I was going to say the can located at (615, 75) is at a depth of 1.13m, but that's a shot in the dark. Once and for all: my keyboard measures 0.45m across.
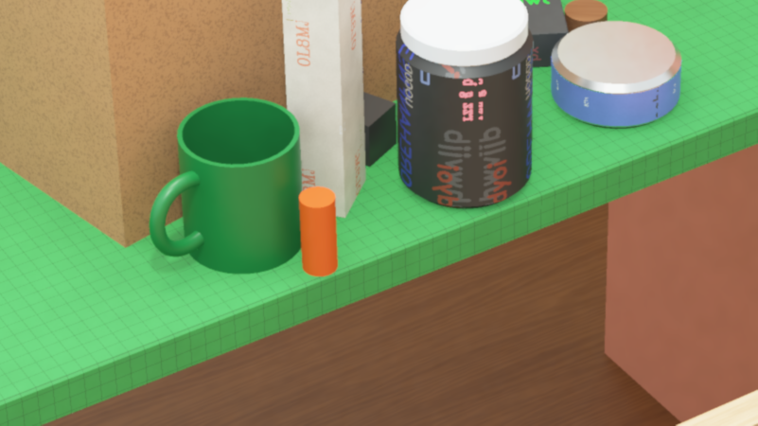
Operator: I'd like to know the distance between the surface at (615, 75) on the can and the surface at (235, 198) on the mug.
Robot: 0.29m.
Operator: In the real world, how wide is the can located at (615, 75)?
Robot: 0.08m.
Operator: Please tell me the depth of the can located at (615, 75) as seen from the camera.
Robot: 1.79m.
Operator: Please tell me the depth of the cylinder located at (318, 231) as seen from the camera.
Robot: 1.66m.
